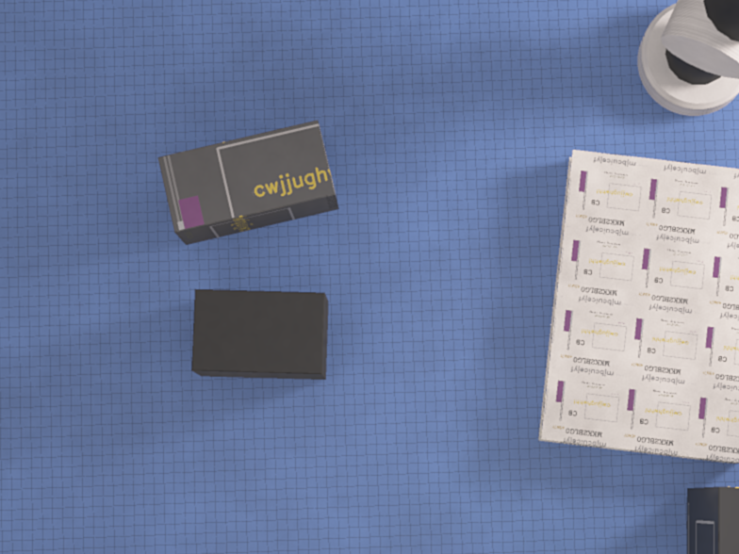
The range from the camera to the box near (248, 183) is 1.5 m.
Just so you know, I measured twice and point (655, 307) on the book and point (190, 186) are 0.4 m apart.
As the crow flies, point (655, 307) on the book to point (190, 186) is 0.4 m.
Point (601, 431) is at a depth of 1.6 m.
